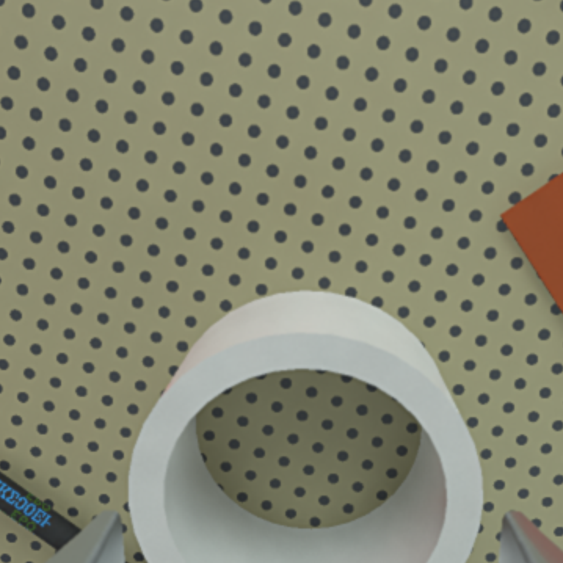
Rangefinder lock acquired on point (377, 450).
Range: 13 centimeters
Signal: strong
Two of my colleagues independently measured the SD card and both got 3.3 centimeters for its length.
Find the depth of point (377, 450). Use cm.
13

